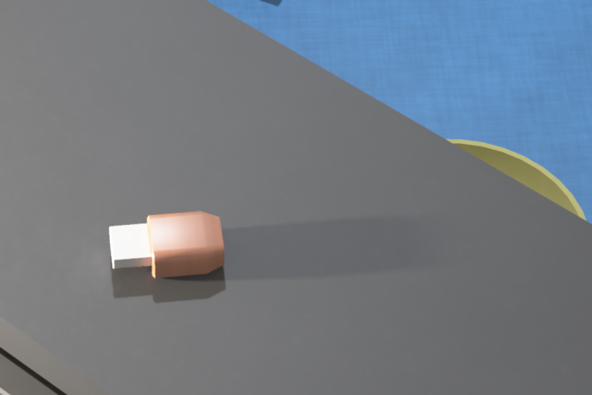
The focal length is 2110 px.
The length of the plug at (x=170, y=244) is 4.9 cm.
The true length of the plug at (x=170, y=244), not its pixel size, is 4.9 cm.
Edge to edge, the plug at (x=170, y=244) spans 2.8 cm.
